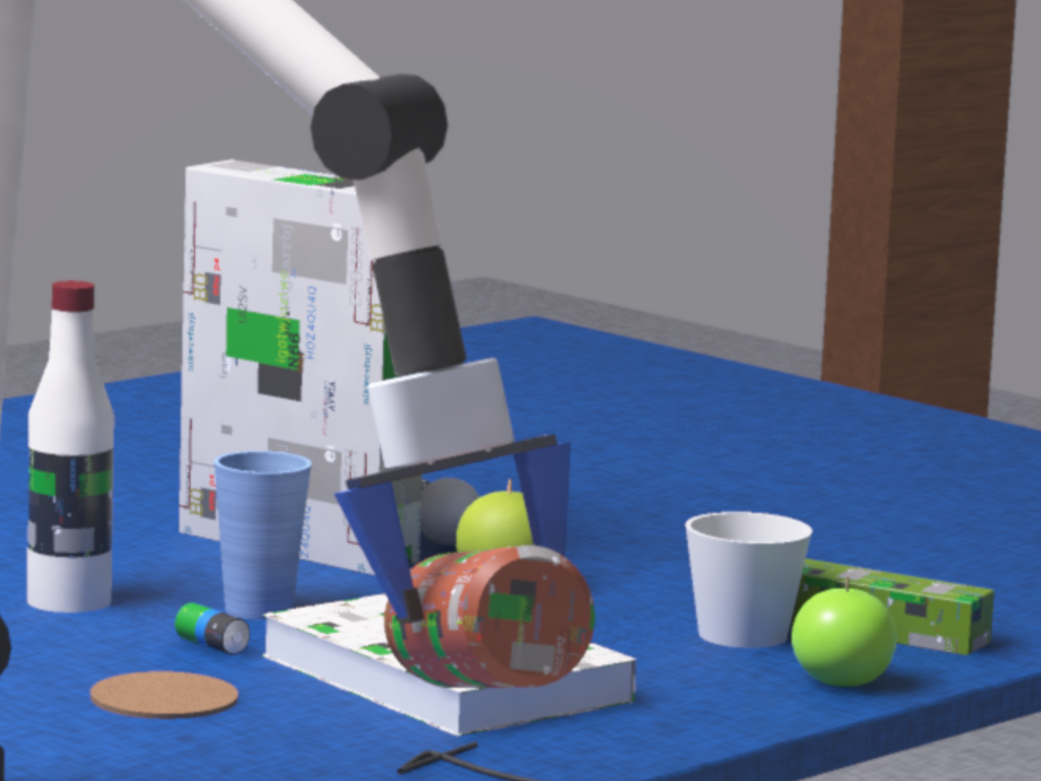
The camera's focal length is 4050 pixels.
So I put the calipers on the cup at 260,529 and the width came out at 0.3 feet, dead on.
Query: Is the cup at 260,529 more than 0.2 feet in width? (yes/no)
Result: Yes.
